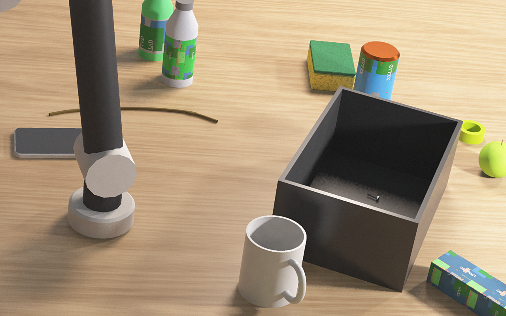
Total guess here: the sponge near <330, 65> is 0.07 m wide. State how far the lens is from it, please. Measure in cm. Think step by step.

Physical span: about 8.4 cm
Endpoints: (308, 64), (354, 68)
Span in the image = sqrt((354 - 308)^2 + (68 - 64)^2) = 46 px
Focal length: about 1200 px
Depth = focal length * physical span / span in the image = 1200 * 8.4 / 46 = 219.1 cm
